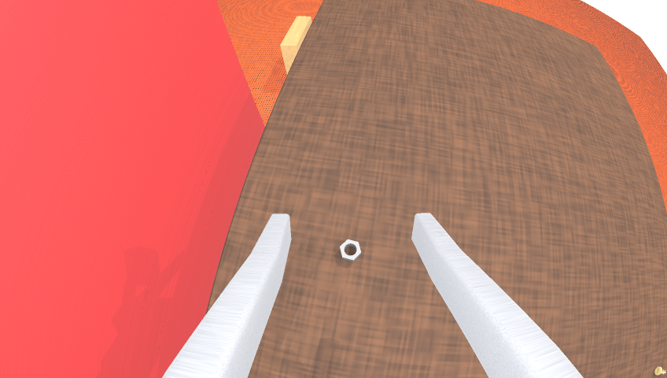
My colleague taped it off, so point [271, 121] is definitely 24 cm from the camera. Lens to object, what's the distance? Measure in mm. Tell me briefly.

The depth is 240 mm.

